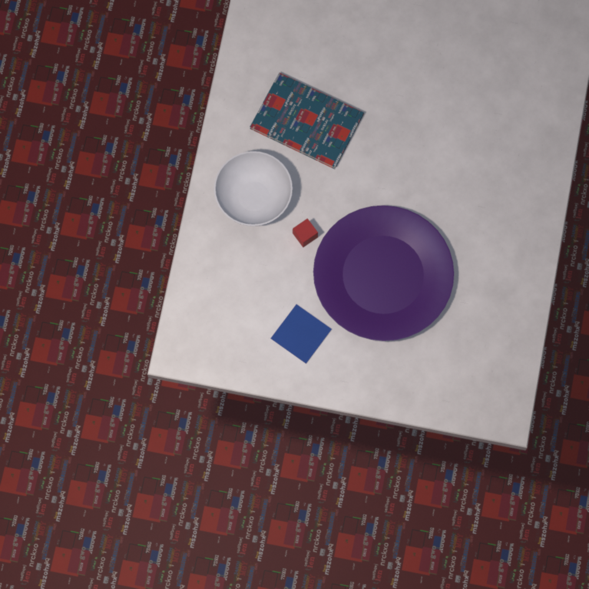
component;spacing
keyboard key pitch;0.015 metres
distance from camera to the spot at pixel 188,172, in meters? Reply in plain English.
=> It's about 4.65 metres away.
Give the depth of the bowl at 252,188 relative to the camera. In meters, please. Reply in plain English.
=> The camera is 3.79 metres from the bowl at 252,188.
